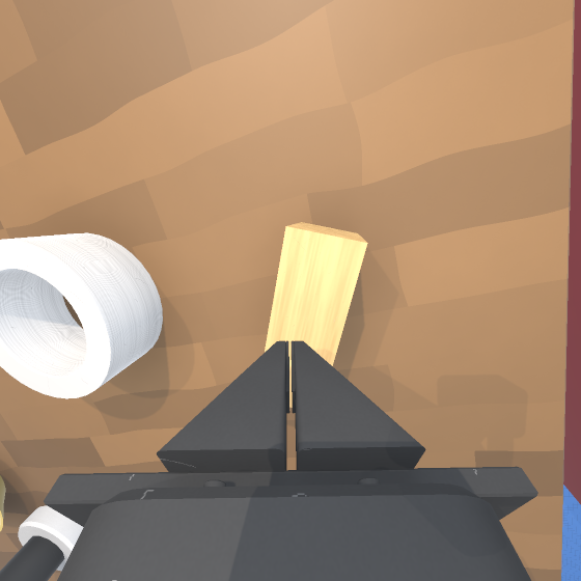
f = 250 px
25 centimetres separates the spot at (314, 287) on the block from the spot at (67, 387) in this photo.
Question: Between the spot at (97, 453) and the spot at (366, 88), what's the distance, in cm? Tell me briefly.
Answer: Straight line: 53.9 centimeters.

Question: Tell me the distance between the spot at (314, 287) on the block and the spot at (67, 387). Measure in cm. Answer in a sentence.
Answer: The answer is 25 centimeters.

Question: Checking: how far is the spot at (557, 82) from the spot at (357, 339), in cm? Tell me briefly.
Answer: Straight line: 22.1 centimeters.

